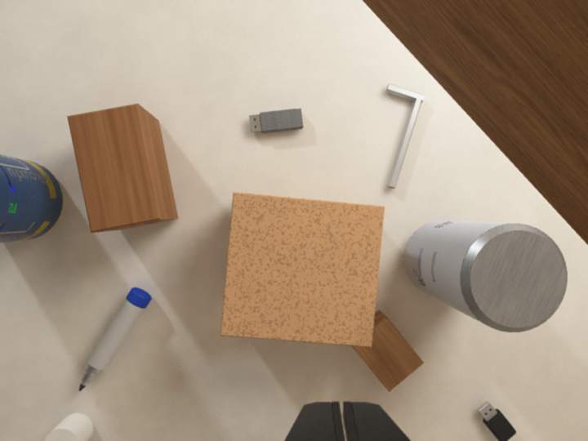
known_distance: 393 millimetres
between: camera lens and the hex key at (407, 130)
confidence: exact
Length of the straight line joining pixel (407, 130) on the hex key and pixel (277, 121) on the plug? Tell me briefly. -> It comes to 118 millimetres.
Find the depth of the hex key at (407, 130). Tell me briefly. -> Depth: 393 millimetres.
